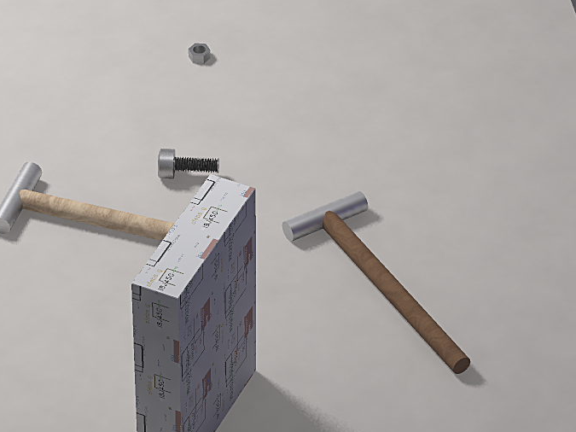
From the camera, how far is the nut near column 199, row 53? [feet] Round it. Approximately 14 ft
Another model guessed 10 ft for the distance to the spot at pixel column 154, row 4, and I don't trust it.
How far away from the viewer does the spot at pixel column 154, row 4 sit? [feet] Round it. Approximately 15 ft
